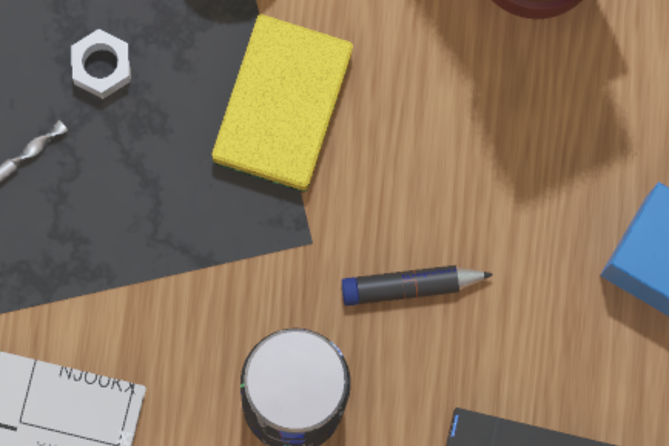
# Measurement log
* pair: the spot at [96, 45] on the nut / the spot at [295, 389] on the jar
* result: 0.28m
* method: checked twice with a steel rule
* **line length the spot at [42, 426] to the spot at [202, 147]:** 0.2m.
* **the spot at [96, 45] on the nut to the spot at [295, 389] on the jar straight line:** 0.28m.
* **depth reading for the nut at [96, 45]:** 1.52m.
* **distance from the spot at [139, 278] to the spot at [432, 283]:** 0.18m.
